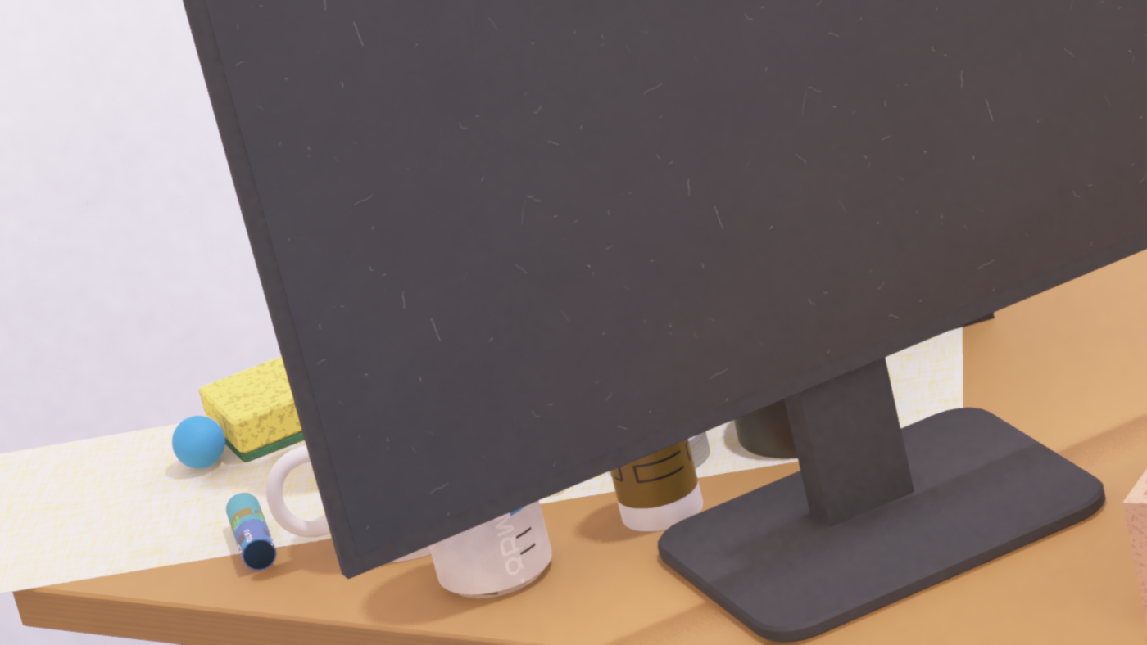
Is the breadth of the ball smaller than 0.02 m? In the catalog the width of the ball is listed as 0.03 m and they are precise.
no
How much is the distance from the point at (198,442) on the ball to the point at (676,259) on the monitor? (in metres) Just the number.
0.44
